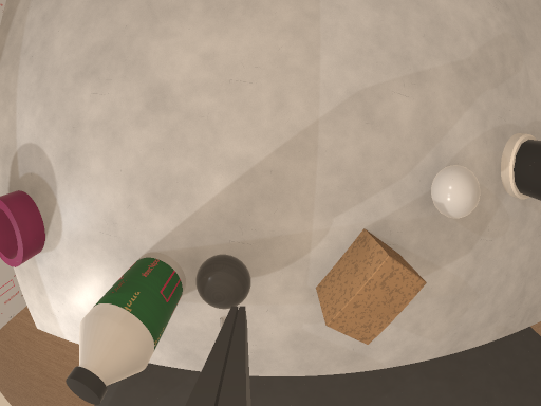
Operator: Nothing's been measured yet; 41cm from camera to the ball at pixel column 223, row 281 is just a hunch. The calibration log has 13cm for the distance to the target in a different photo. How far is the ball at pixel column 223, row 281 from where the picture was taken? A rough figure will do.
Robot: ~23cm
